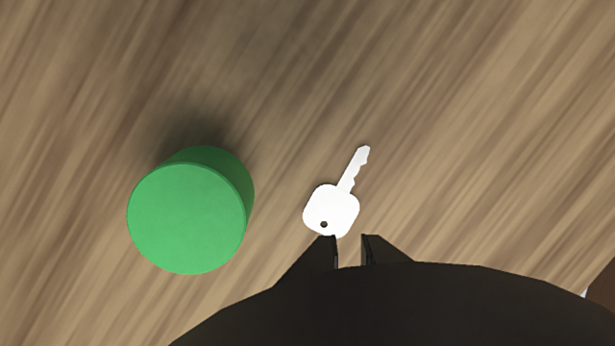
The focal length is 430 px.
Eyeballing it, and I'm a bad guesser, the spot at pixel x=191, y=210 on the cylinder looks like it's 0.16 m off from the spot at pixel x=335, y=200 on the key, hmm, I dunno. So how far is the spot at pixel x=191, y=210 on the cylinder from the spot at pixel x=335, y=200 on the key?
~0.07 m
